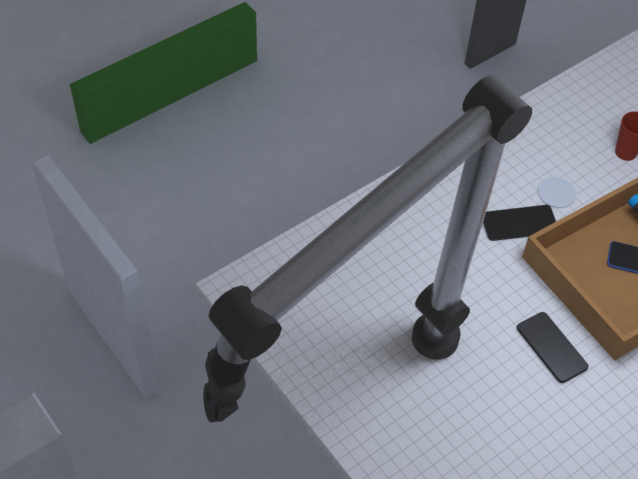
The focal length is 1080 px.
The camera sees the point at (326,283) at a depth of 2.3 meters.
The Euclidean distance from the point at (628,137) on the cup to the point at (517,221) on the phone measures 0.3 meters.
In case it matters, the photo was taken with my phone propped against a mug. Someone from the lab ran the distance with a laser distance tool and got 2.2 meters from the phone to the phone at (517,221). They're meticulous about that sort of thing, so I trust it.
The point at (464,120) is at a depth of 1.5 meters.
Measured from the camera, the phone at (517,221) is 2.2 meters away.
